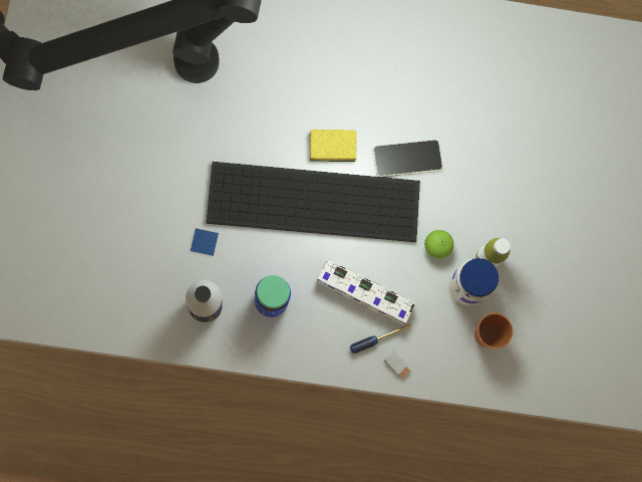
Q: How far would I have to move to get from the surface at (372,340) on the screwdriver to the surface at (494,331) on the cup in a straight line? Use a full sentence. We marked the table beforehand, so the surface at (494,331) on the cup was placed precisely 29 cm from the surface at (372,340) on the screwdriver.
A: Taking depth into account, the surface at (372,340) on the screwdriver and the surface at (494,331) on the cup are 29 cm apart.
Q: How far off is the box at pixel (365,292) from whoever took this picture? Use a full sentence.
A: The range from the camera to the box at pixel (365,292) is 252 cm.
